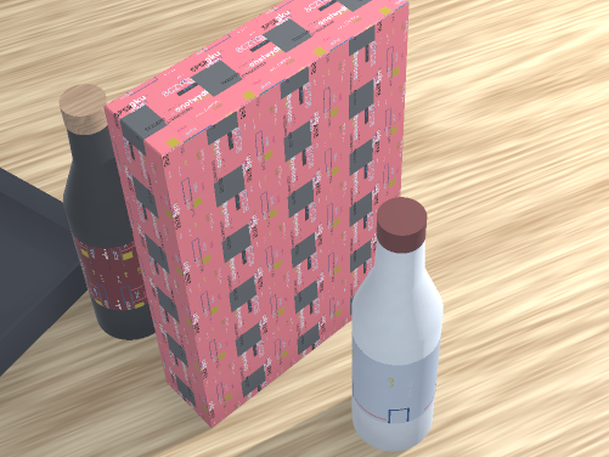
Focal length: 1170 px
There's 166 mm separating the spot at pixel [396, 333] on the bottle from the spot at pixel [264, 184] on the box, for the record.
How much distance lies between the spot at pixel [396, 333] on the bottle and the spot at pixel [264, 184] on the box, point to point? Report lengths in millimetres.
166 mm
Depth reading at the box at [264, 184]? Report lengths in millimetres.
957 mm
